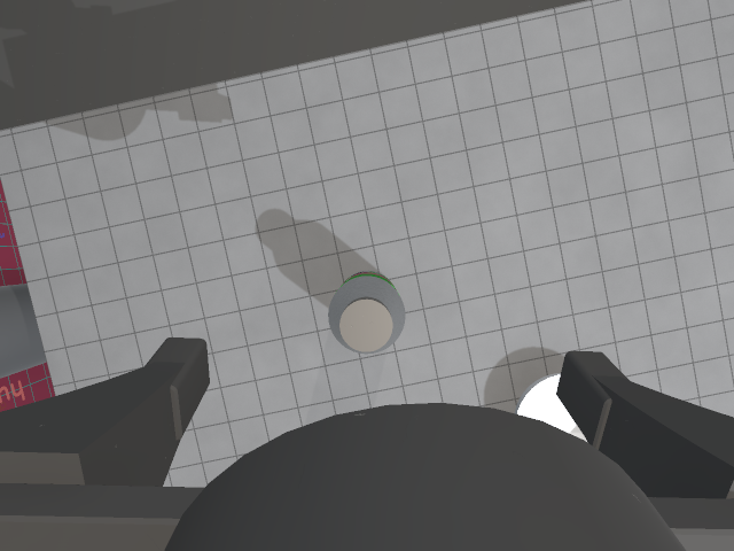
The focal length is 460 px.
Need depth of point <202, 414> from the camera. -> approximately 39.5cm
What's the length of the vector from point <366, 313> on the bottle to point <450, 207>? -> approximately 16.1cm
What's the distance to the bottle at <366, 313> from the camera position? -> approximately 26.1cm
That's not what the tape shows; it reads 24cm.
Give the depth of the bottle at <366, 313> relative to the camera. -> 24cm
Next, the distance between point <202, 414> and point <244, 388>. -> approximately 4cm
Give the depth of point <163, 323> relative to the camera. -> approximately 36cm
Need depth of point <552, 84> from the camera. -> approximately 34.7cm
